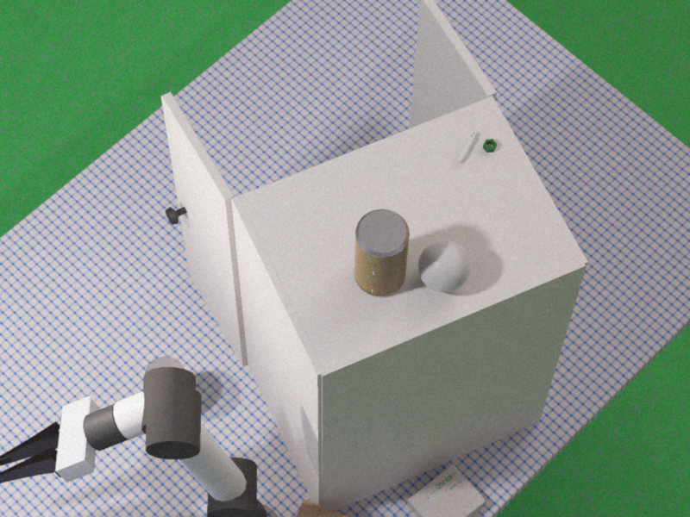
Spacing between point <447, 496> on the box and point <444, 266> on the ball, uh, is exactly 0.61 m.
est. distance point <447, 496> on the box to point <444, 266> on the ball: 0.61 m
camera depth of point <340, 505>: 2.74 m
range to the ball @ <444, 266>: 2.24 m
